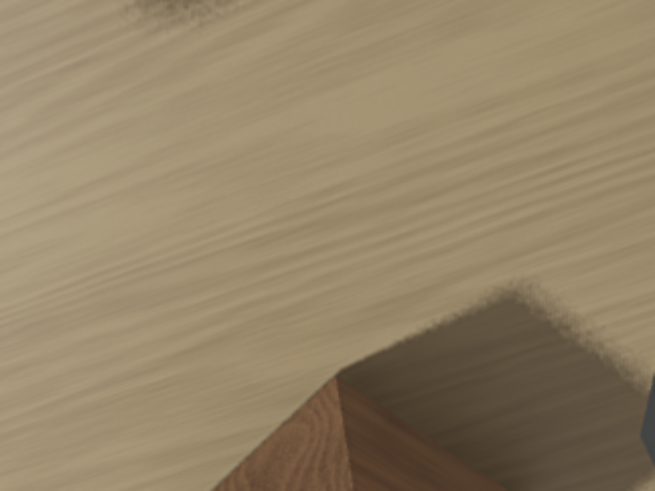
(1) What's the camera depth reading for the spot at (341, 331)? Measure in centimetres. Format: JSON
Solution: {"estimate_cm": 19.2}
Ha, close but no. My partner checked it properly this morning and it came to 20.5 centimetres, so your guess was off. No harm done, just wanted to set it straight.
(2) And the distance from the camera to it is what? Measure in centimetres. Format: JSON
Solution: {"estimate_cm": 20.5}
